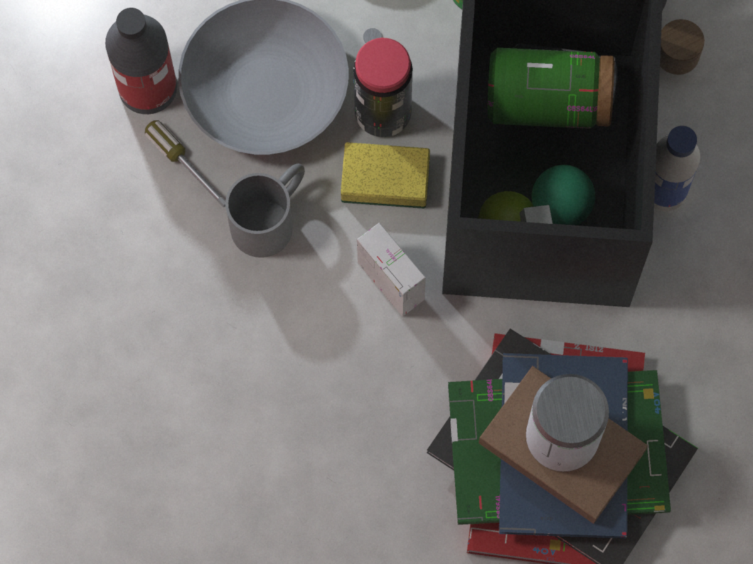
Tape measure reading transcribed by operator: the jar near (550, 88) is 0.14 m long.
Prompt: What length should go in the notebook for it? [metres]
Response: 0.14

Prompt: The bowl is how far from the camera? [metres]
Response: 2.83

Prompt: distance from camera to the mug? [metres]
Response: 2.78

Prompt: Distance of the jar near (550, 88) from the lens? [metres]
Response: 2.6

